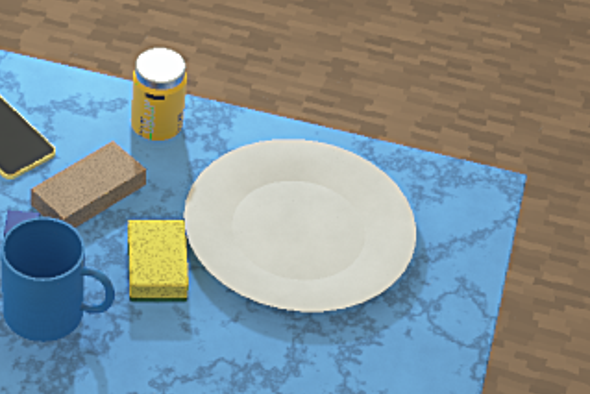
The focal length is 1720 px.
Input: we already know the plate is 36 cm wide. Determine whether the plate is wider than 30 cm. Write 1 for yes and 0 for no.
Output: 1
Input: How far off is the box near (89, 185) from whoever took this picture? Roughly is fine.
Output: Depth: 272 cm.
